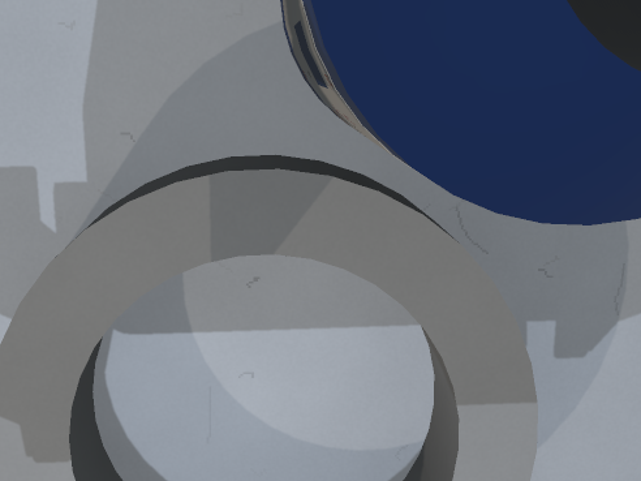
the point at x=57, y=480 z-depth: 161 mm.
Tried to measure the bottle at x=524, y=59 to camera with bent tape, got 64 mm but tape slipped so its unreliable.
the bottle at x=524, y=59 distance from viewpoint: 70 mm.
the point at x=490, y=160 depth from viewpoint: 83 mm.
